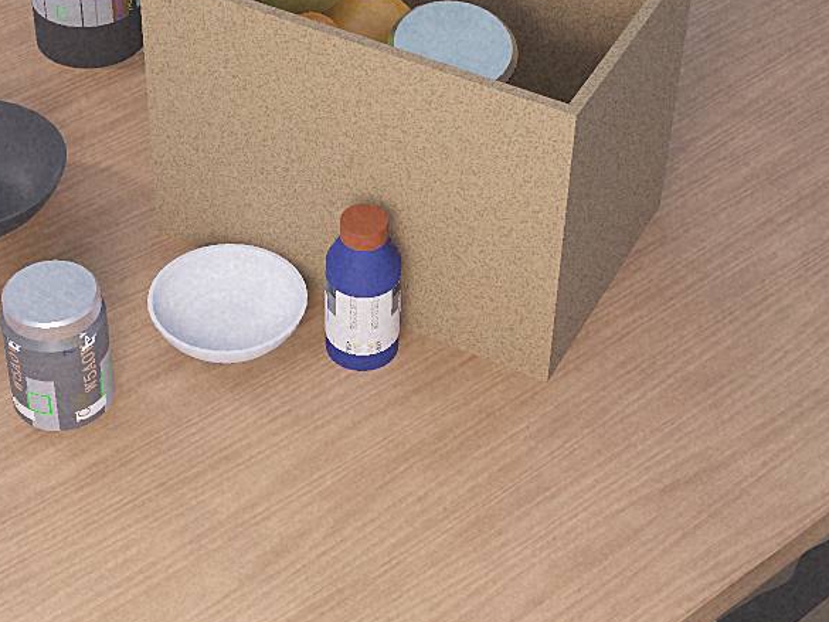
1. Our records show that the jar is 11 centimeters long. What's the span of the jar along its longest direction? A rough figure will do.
11 centimeters.
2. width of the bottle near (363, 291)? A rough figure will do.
5 centimeters.
